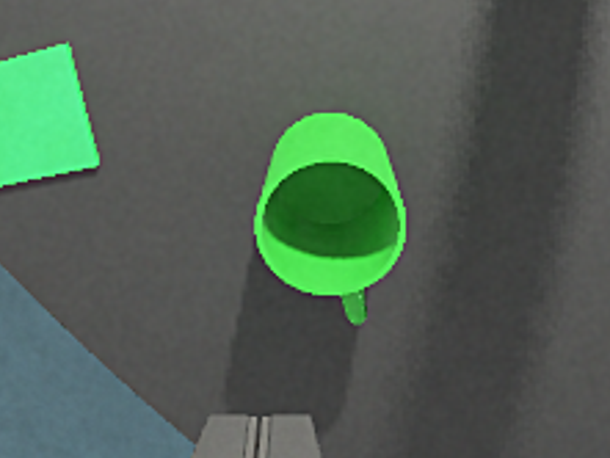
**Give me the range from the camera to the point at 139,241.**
approx. 0.42m

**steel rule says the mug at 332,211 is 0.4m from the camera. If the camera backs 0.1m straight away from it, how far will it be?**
0.5m

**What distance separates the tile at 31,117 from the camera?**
approx. 0.38m

